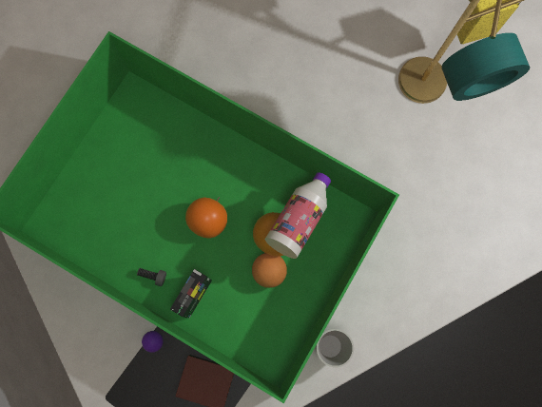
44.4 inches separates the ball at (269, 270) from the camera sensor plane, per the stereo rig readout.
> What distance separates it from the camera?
44.4 inches
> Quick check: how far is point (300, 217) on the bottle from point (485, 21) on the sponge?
approx. 18.2 inches
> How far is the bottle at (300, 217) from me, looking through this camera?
approx. 41 inches
